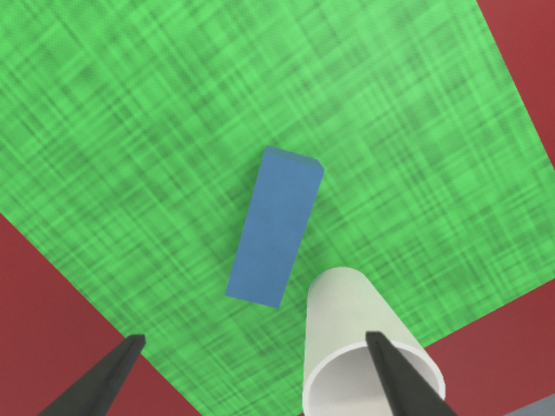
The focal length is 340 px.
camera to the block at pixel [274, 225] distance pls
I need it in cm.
21.2

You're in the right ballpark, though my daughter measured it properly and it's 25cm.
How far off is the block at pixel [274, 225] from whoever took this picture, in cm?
25

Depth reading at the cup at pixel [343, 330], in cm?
21.1

